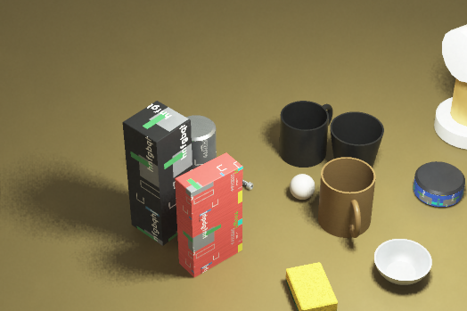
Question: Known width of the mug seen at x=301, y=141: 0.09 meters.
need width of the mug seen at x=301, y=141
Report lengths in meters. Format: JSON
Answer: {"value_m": 0.09}

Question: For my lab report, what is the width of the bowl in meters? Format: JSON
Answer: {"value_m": 0.1}

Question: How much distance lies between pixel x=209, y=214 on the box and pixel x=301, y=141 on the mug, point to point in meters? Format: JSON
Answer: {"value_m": 0.32}

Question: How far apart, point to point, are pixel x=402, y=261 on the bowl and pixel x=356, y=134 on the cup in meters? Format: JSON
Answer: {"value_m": 0.3}

